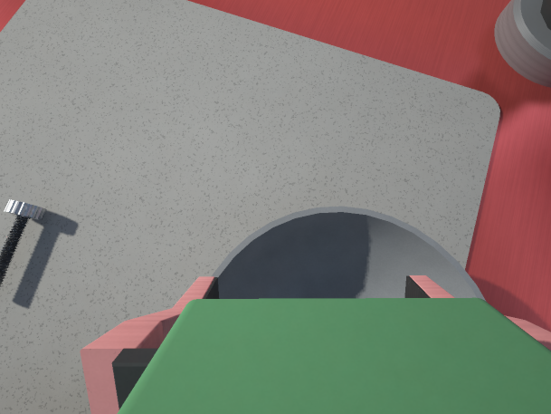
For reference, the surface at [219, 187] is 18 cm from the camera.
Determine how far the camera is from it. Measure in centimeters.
18 centimeters, as you mentioned.

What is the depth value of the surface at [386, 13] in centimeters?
21.7 centimeters from the camera.

